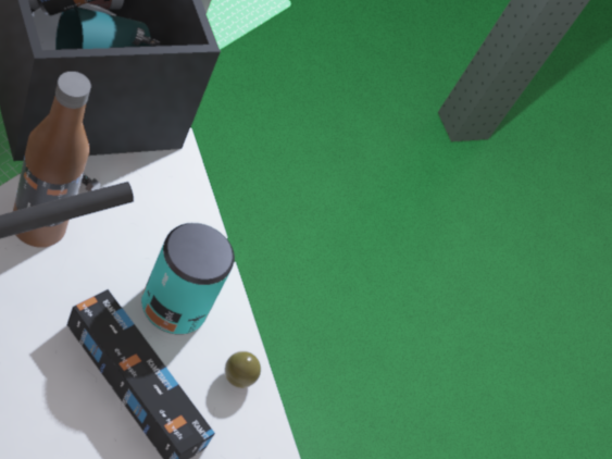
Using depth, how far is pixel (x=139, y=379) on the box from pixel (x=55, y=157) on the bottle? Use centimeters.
23
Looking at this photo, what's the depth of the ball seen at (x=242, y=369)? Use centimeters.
117.2
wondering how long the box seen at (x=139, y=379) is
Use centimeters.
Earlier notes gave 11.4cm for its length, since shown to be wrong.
19
